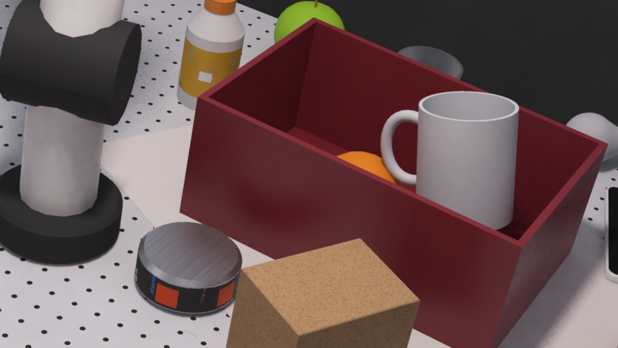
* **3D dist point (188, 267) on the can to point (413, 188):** 29.3 centimetres
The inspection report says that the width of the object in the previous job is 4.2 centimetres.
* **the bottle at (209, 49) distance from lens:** 139.3 centimetres
